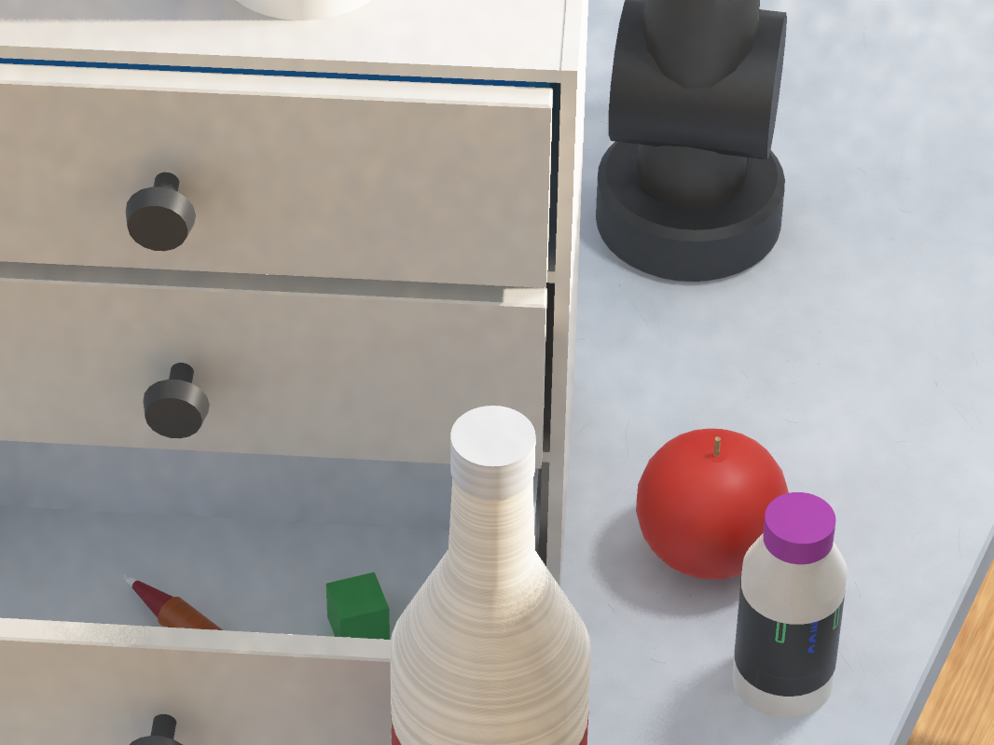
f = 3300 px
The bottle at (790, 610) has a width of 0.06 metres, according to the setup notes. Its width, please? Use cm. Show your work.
True size = 6.0 cm (from the question)
So the width is 6.0 cm.
